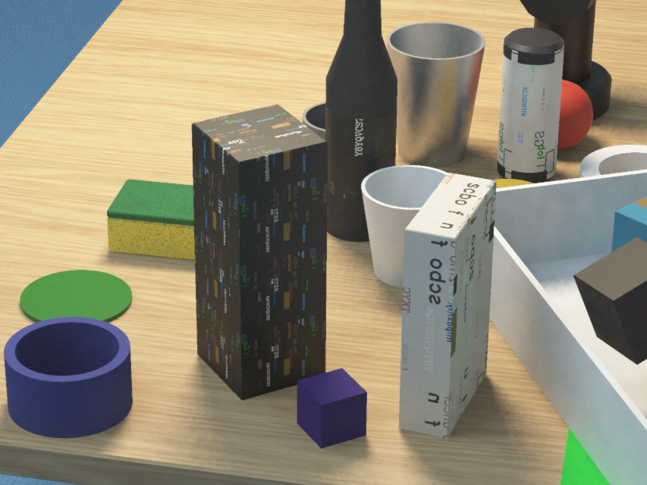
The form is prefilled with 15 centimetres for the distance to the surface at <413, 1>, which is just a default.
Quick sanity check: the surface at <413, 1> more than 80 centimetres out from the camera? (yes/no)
yes
